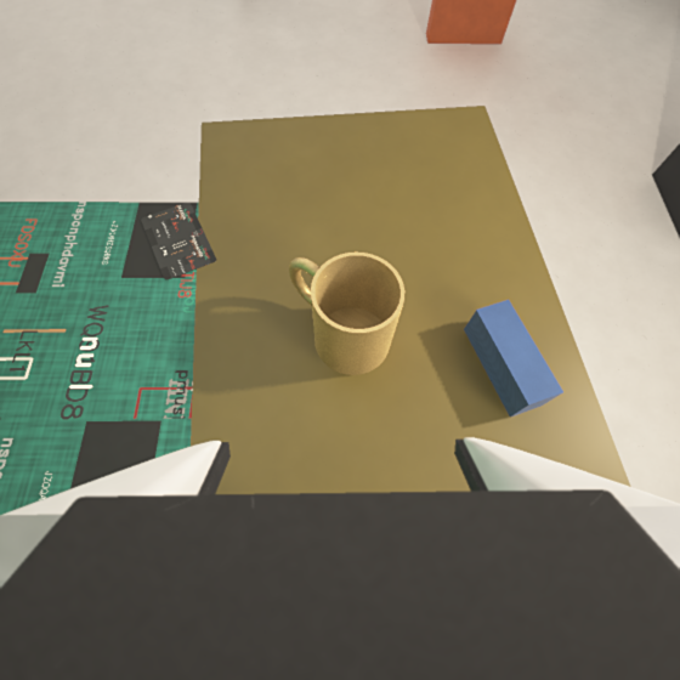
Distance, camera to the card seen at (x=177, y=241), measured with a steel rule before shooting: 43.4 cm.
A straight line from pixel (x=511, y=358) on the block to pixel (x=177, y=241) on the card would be 34.1 cm long.
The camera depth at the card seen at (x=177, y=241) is 43.4 cm.
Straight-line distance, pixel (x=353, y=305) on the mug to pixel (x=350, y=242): 8.1 cm.
